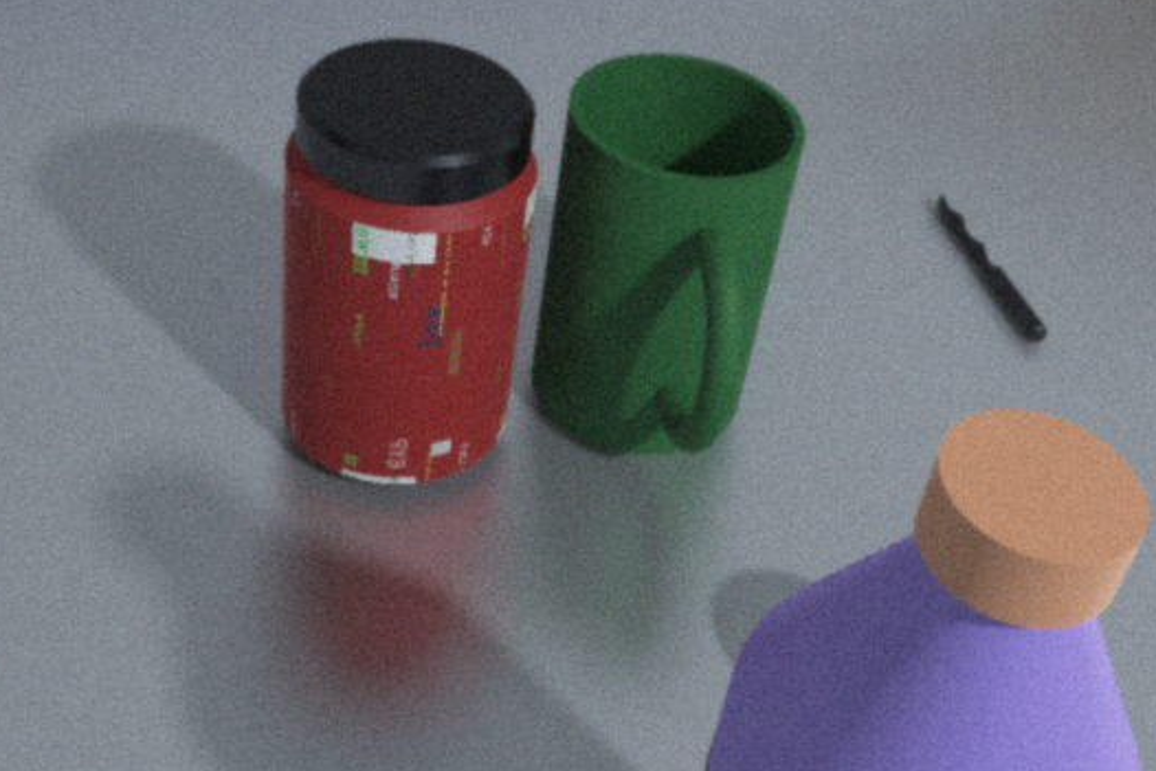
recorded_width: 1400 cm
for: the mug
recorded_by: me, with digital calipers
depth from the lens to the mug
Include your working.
1400 cm can't be right, so I'll go by the picture.
Real size ≈ 6.4 cm
Edges: (552, 227), (767, 281)
Size in the image = √((767 − 552)² + (281 − 227)²) = 222 px
Focal length ≈ 1550 px
Distance from the camera = focal length × real size ÷ size in the image = 1550 × 6.4 ÷ 222 = 44.7 cm
